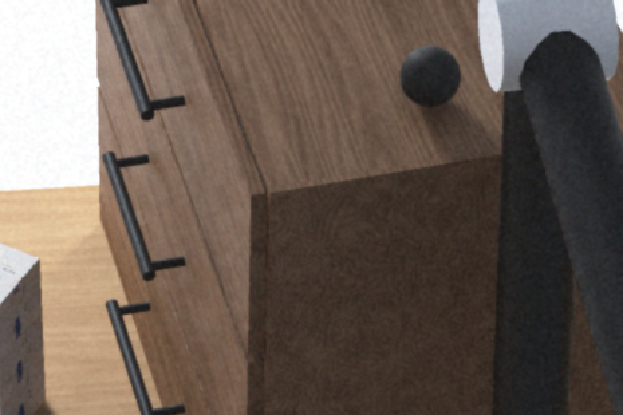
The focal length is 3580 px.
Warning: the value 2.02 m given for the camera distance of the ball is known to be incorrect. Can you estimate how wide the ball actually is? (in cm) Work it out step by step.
Depth ≈ 248.5 cm
Edges: (399, 76), (460, 76)
Span in the image = 460 - 399 = 61 px
Actual span = depth * span in the image / focal length = 248.5 * 61 / 3580 = 4.2 cm
